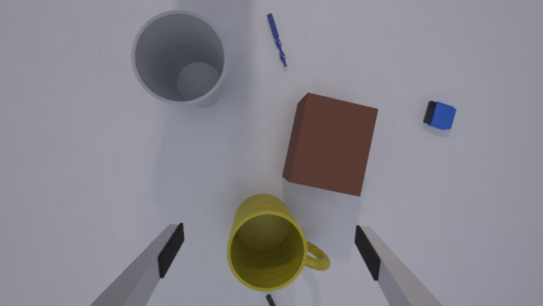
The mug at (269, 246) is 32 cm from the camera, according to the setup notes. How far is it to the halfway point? 16 cm.
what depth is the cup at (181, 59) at 29.4 cm.
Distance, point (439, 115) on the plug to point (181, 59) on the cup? 31.2 cm.
